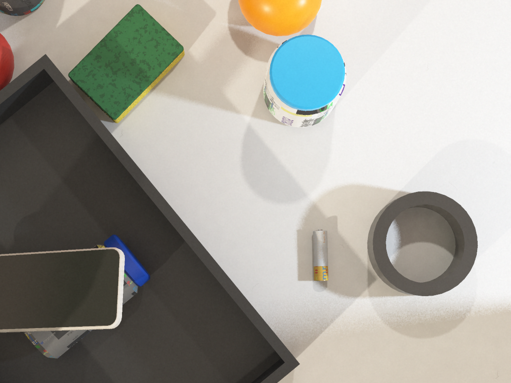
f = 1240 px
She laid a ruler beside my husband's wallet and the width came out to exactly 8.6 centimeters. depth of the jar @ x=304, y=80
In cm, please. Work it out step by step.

Real span ≈ 7.2 cm
Endpoints: (268, 62), (338, 99)
Span in the image = √((338 − 268)² + (99 − 62)²) = 79 px
Distance = focal length × real span ÷ span in the image = 1240 × 7.2 ÷ 79 = 113.0 cm
